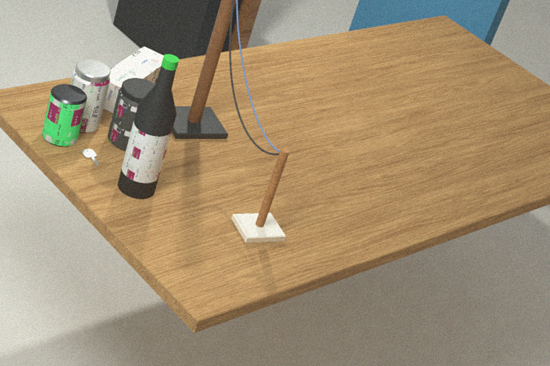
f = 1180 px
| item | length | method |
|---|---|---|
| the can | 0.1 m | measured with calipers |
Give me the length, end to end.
0.1 m.
